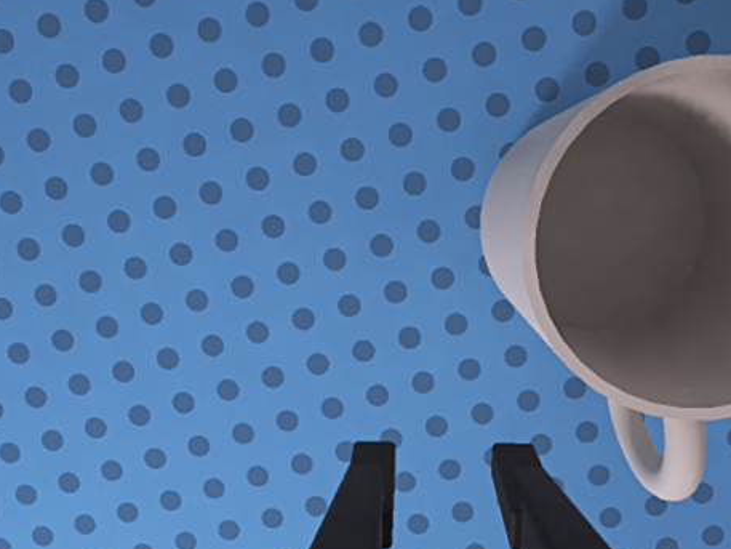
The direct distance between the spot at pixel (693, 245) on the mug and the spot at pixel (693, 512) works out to 11 cm.
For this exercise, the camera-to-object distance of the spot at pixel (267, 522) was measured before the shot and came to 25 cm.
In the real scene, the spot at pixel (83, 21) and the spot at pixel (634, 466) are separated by 25 cm, point to point.
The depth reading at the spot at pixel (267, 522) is 25 cm.
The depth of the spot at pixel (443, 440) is 24 cm.
